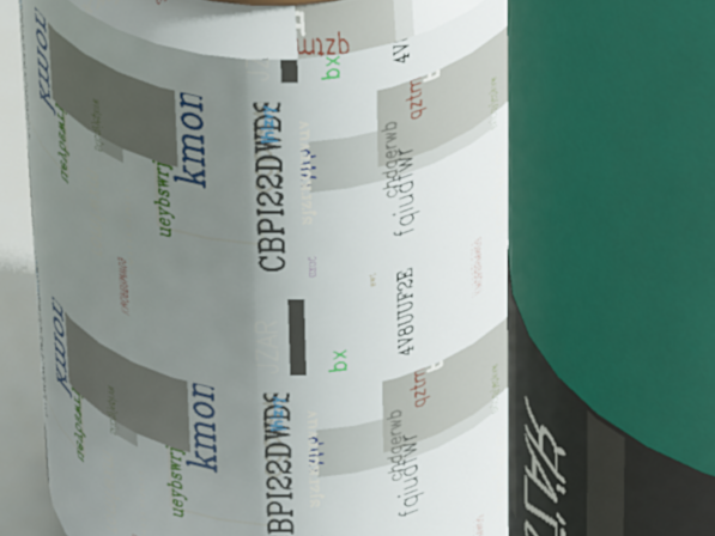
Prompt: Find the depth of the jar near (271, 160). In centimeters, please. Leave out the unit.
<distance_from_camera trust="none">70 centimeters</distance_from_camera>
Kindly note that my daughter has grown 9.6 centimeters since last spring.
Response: 88.8

